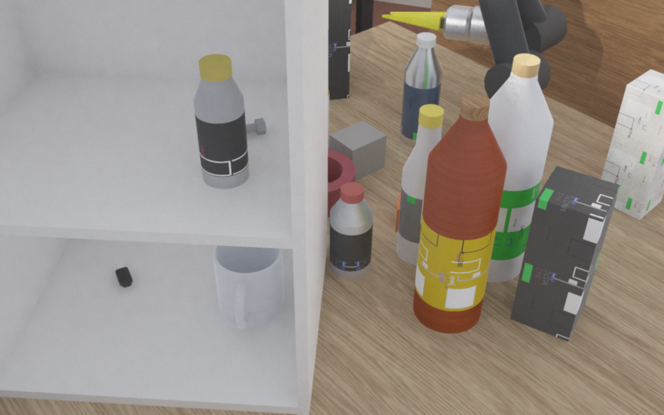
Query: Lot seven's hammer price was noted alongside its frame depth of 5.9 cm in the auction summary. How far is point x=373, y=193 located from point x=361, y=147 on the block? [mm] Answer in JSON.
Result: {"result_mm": 73}
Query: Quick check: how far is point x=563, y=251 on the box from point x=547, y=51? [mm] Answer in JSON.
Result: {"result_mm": 798}
